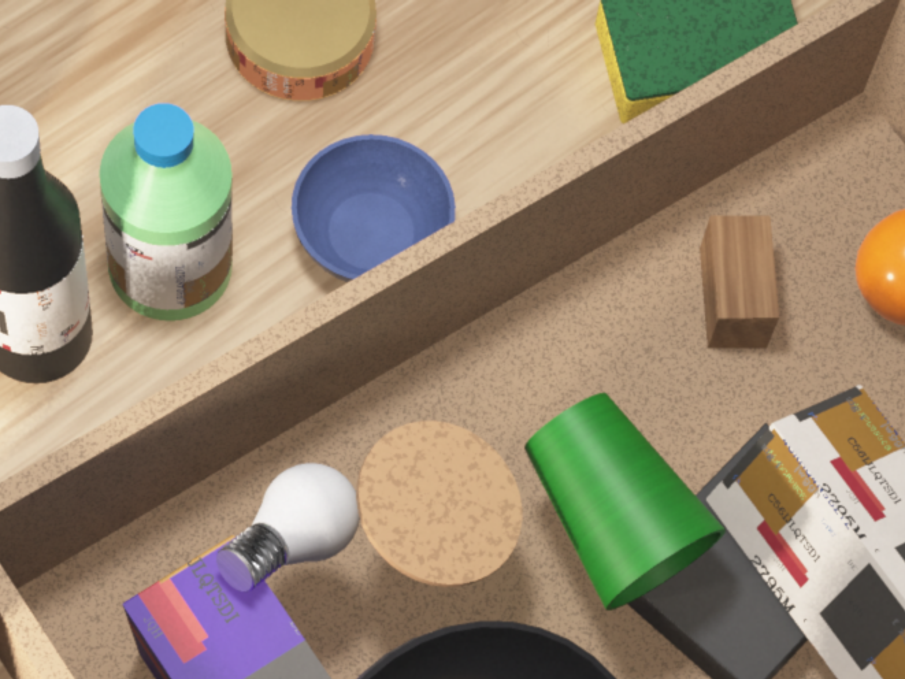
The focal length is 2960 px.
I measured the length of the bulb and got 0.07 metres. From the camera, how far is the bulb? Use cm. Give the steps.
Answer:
True size ≈ 7.0 cm (as stated)
Edge pixels: (221, 549), (355, 494)
Apparent size = √((355 - 221)² + (549 - 494)²) = 145 px
Distance from the camera = focal length × true size / apparent size = 2960 × 7.0 / 145 = 142.9 cm
